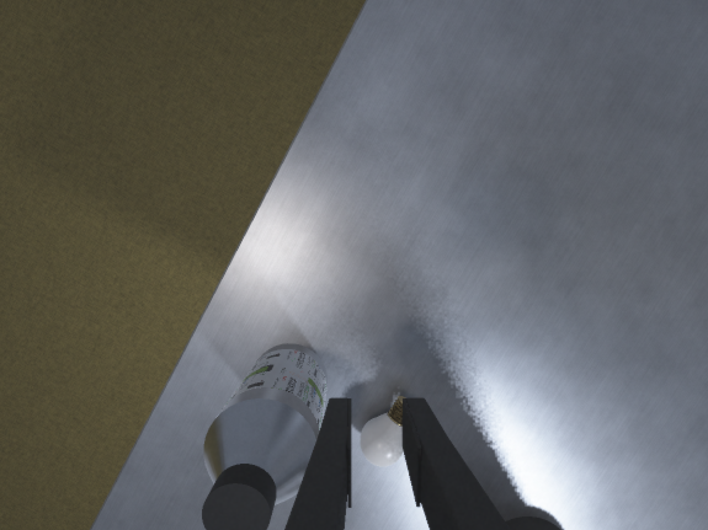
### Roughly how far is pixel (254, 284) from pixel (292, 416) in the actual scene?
about 126 mm

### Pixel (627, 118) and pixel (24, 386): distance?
about 1739 mm

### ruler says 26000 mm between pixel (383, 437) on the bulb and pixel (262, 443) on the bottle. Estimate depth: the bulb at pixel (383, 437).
about 259 mm

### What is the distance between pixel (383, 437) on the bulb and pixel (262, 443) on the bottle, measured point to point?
About 122 mm, going by the photo. Is 26000 mm a typo?

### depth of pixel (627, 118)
about 276 mm

